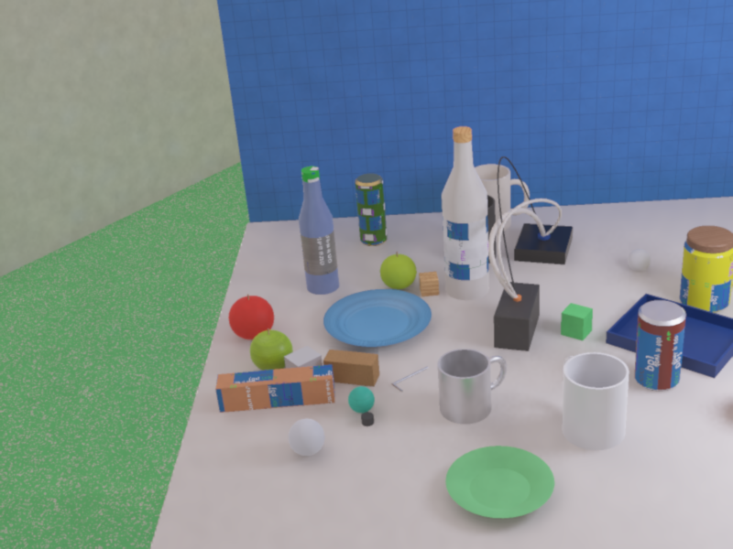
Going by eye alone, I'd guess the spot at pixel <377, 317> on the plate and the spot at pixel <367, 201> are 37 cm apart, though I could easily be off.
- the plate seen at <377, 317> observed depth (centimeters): 175
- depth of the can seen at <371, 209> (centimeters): 194
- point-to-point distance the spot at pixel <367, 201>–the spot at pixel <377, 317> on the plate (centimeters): 28
